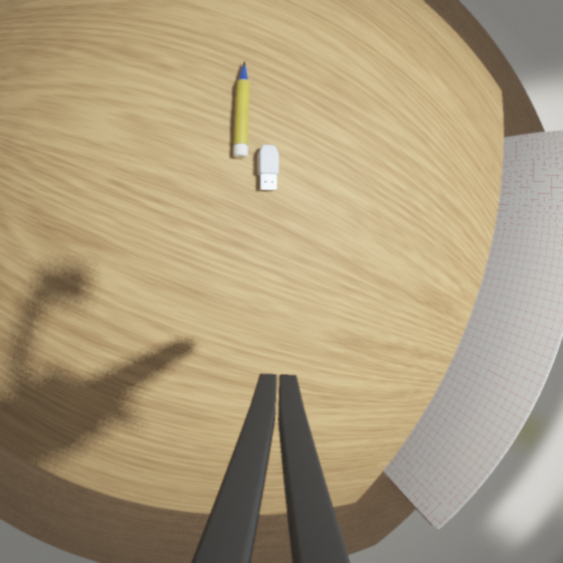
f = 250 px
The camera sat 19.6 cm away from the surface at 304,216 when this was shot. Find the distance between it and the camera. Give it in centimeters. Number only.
19.6
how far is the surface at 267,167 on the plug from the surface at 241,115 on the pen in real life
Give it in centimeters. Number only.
4.6
